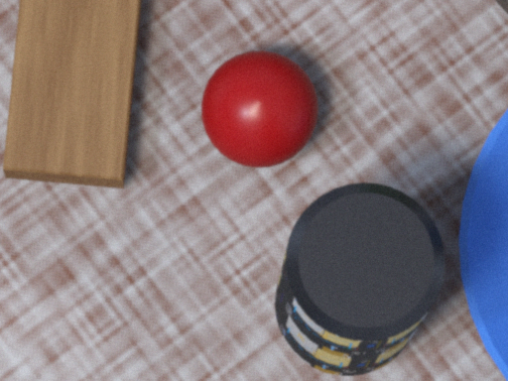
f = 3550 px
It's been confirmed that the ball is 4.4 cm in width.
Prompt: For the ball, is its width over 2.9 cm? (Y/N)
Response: Y

